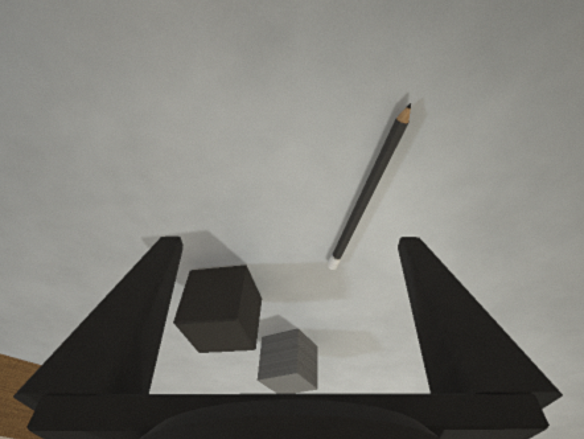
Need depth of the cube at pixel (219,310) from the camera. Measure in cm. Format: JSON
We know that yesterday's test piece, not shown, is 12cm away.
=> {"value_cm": 24.4}
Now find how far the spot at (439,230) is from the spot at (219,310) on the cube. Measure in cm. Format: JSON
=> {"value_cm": 16.2}
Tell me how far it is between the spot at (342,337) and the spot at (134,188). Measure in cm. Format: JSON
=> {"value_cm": 24.3}
